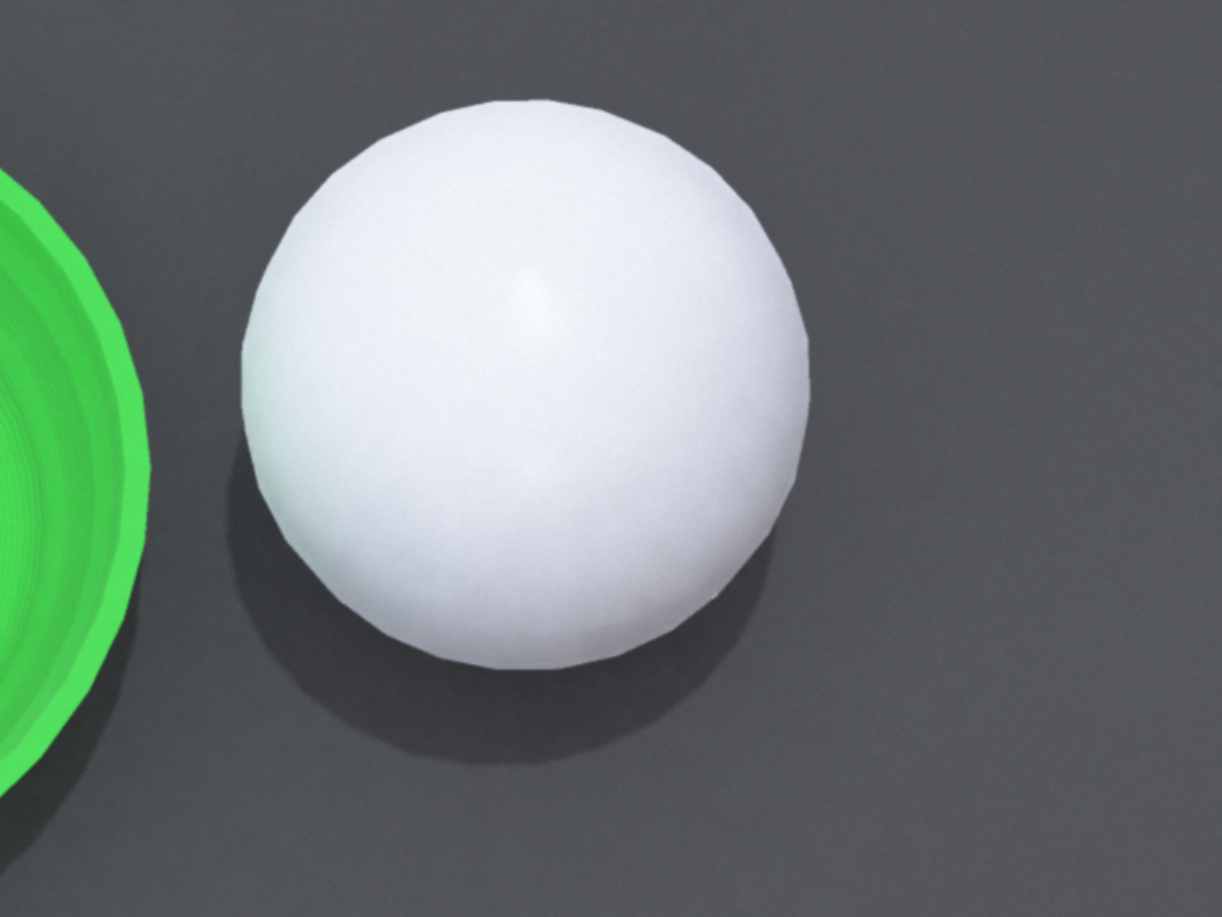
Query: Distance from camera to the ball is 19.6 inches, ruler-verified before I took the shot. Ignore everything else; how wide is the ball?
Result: Width-wise, the ball comes in at 2.4 inches.
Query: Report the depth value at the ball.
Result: The camera is separated from the ball by 19.6 inches.
